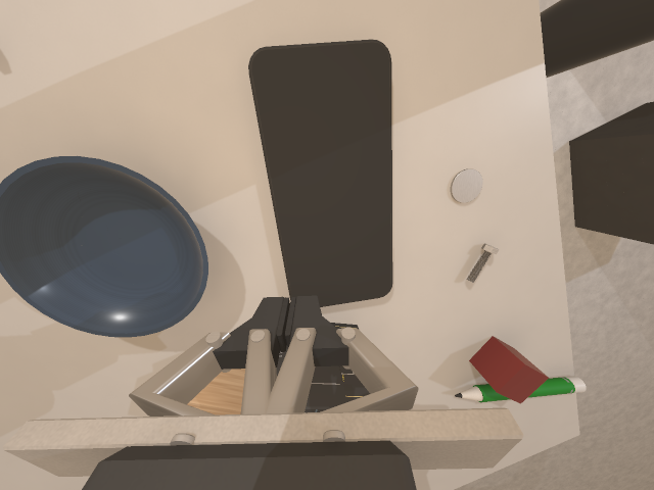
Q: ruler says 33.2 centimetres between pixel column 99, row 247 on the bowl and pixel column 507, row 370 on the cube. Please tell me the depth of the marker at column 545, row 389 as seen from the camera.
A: 24.3 centimetres.
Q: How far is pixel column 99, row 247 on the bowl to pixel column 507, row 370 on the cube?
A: 33.2 centimetres.
